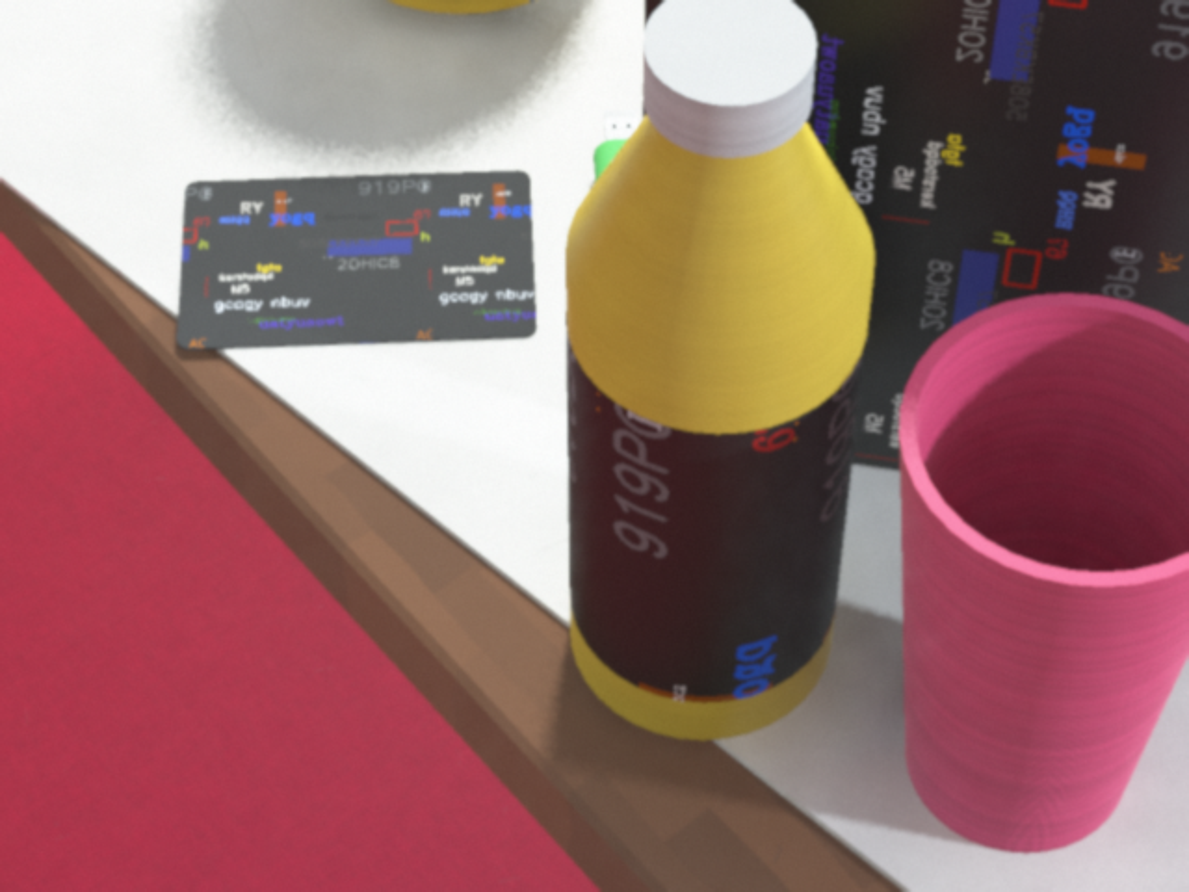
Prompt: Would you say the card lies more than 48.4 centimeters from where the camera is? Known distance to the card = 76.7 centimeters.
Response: Yes

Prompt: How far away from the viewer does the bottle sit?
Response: 57.6 centimeters

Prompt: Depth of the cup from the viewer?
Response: 64.2 centimeters

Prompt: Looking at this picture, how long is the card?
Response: 9.2 centimeters

